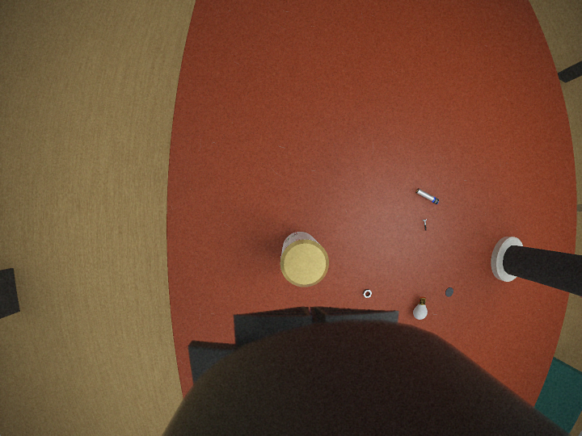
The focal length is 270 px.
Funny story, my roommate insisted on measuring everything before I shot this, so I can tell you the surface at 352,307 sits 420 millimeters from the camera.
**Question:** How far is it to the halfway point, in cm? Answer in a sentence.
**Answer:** That comes to 21cm.

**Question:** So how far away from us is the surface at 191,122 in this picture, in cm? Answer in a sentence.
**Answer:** That's 41.3cm.

